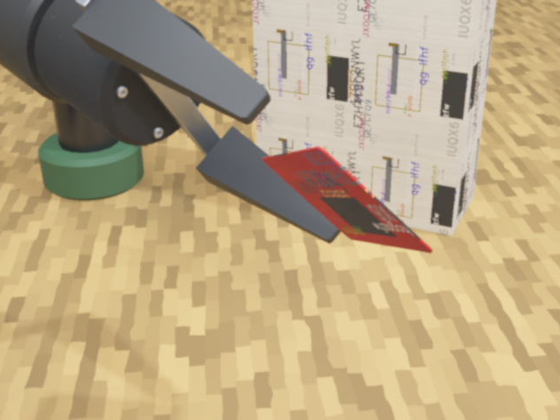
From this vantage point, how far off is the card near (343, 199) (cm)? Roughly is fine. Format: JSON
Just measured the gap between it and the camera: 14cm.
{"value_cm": 14}
